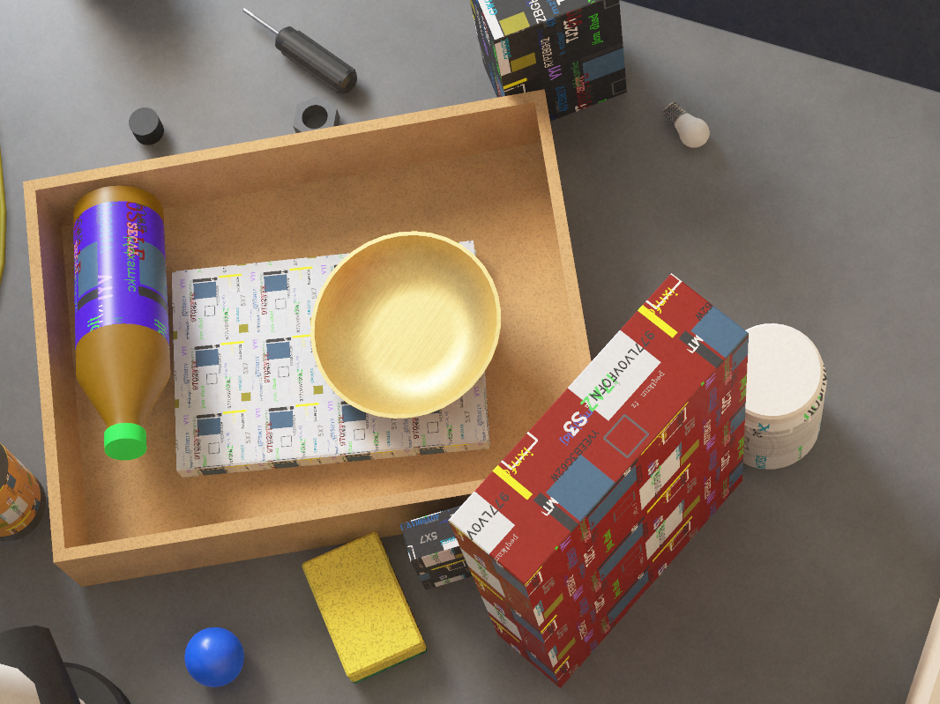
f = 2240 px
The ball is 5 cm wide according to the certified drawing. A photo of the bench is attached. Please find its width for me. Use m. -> 0.05 meters
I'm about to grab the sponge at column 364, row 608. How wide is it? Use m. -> about 0.07 meters
